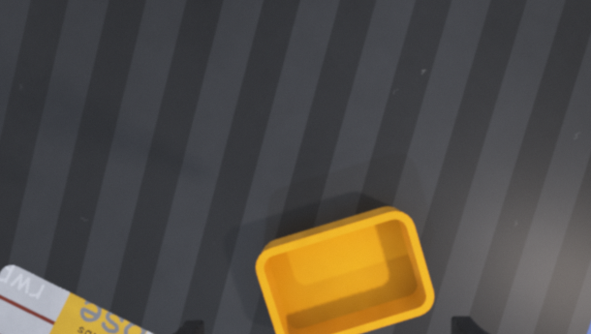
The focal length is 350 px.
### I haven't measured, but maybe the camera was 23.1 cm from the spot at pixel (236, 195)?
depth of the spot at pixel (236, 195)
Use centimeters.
Approximately 26.9 centimetres.

